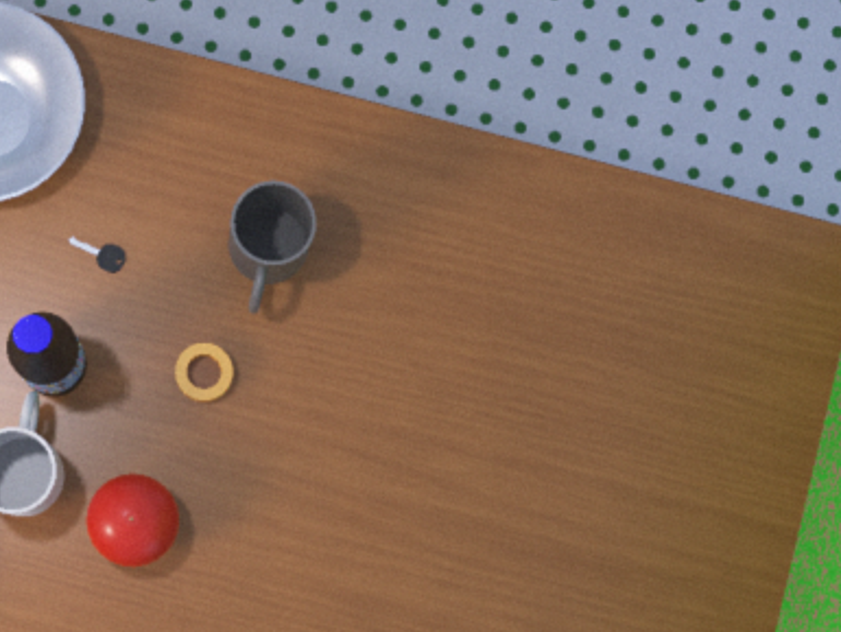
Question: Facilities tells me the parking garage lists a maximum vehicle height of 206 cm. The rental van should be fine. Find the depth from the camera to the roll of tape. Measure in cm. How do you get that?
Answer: Actual size: about 5.1 cm
Edges: (183, 352), (223, 392)
Apparent size = sqrt((223 - 183)^2 + (392 - 352)^2) = 57 px
Focal length: about 1870 px
Distance = focal length * actual size / apparent size = 1870 * 5.1 / 57 = 167.3 cm
